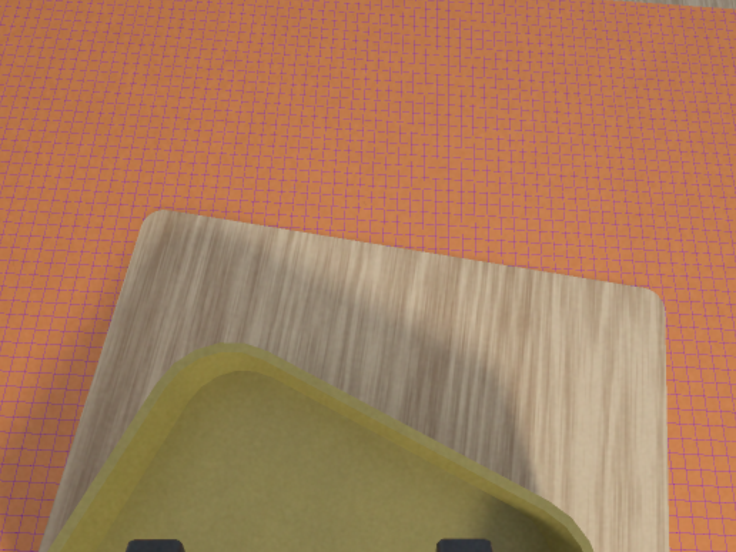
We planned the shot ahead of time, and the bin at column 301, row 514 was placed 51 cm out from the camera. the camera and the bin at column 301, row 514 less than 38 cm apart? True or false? false
